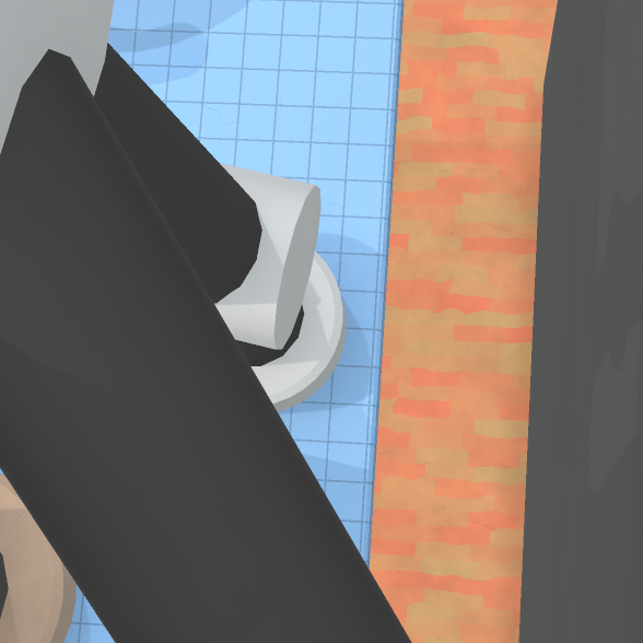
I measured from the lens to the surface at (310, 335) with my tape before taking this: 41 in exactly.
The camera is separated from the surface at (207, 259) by 29 in.
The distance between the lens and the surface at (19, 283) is 15 in.
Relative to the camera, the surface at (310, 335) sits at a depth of 41 in.
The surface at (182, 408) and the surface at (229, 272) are 15 in apart.
